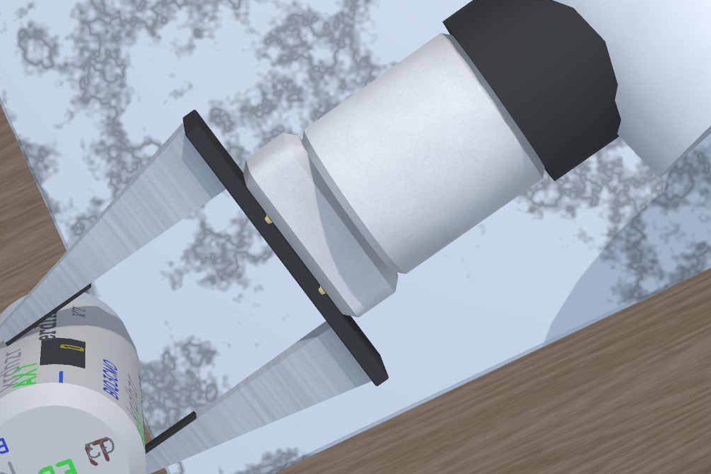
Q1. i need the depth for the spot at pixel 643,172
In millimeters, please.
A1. About 1091 mm

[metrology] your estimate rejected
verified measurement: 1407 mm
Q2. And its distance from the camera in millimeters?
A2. 1407 mm

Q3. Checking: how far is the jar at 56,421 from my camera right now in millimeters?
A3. About 878 mm

